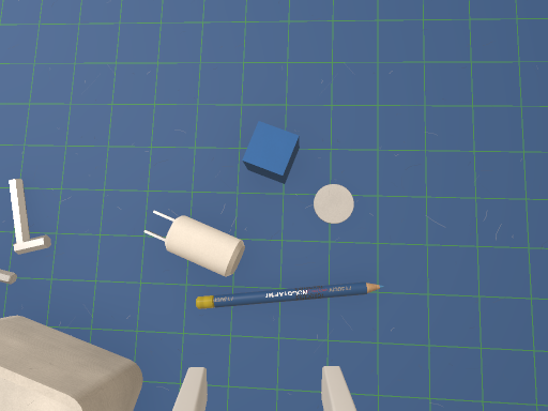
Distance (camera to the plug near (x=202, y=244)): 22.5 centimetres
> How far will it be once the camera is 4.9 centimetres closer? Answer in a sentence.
That would be 17.6 centimetres.
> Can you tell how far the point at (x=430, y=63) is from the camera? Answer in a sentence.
Along the camera's viewing axis, the point at (x=430, y=63) is 25.3 centimetres out.
